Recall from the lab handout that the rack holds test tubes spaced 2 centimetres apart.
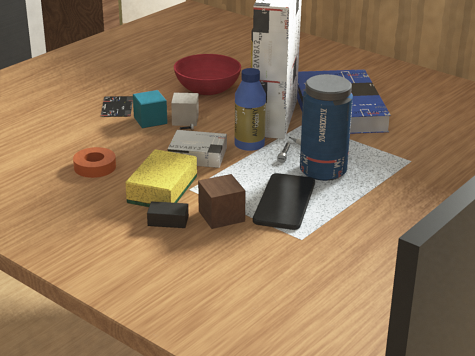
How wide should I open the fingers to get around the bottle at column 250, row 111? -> Approximately 5 centimetres
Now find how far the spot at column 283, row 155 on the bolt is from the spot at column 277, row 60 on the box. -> Approximately 16 centimetres
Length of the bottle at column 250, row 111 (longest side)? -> Approximately 14 centimetres
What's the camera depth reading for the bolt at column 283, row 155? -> Approximately 147 centimetres
